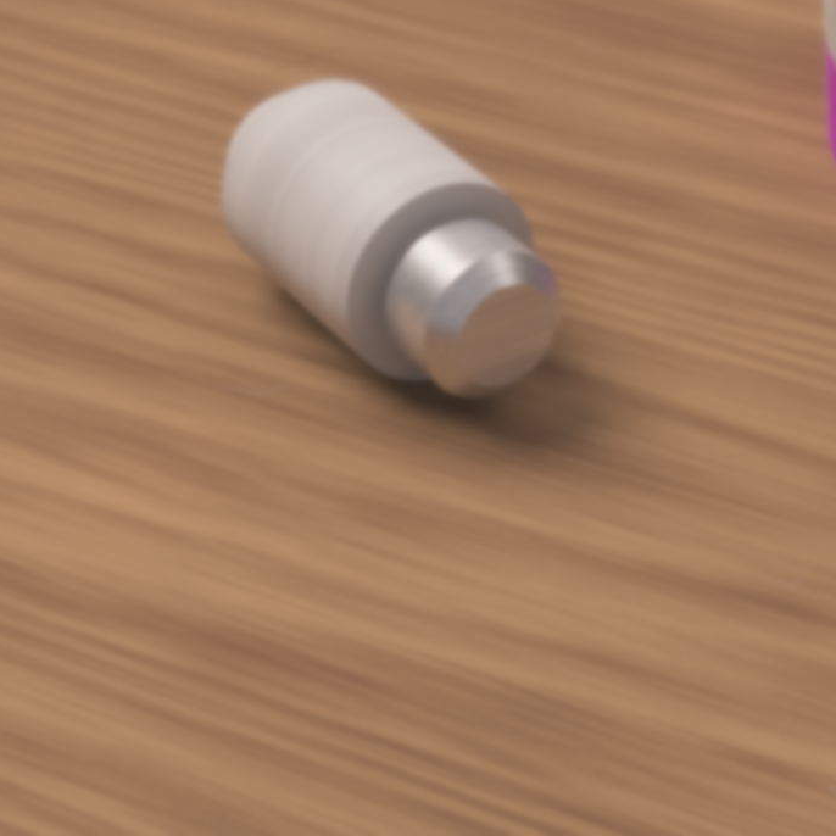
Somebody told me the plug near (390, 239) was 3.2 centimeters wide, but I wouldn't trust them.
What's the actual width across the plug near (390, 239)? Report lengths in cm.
2.4 cm
